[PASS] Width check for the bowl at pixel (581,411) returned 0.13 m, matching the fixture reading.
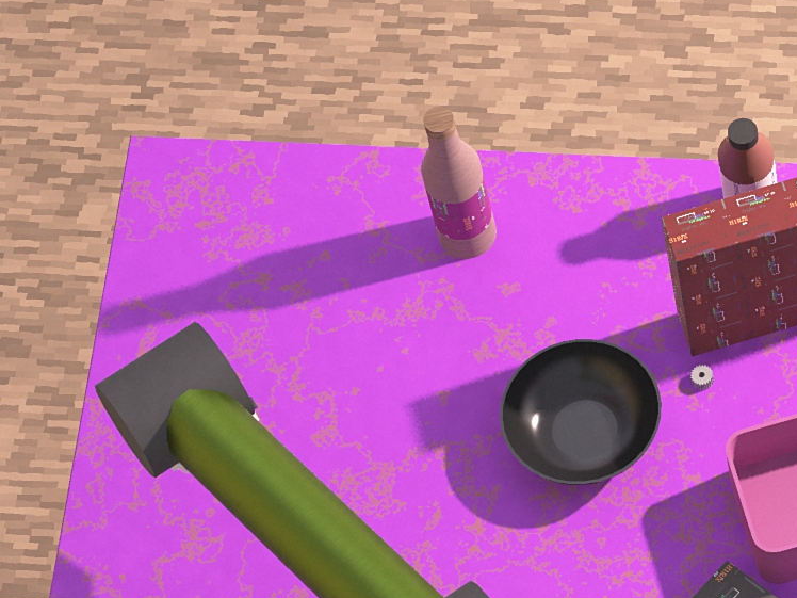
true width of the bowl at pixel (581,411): 0.13 m
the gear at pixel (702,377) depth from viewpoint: 3.45 m
